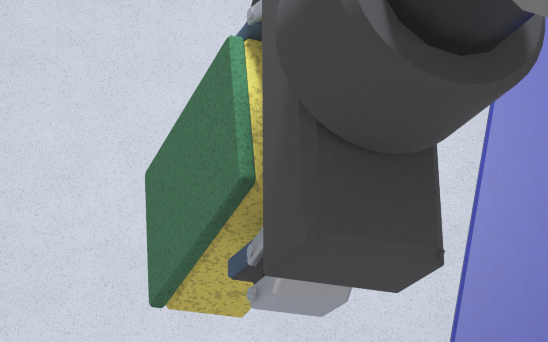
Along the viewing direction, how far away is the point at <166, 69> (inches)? 71.6 inches
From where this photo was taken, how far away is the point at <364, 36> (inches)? 14.2 inches
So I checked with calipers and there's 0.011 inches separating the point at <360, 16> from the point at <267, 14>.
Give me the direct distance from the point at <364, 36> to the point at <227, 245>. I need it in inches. 5.7 inches
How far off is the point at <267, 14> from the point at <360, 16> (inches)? Roughly 3.3 inches. The 0.011 inches figure must have the wrong number or unit.
